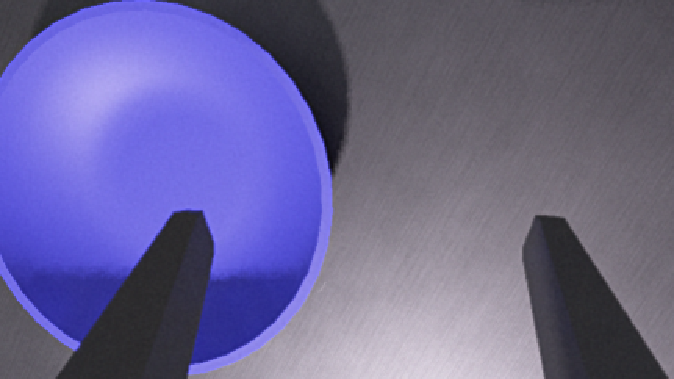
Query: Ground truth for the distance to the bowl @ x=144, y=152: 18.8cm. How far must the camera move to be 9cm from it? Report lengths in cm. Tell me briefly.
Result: That comes to 9.8cm.
